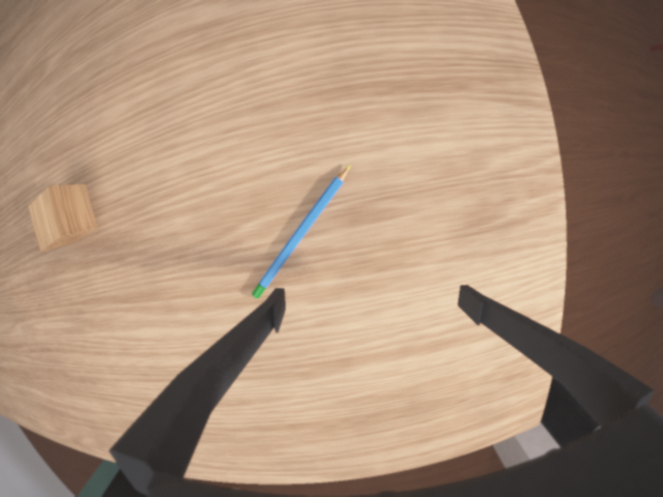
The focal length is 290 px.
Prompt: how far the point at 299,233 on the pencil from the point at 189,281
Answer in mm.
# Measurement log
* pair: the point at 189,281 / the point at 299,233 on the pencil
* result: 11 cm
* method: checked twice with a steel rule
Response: 110 mm

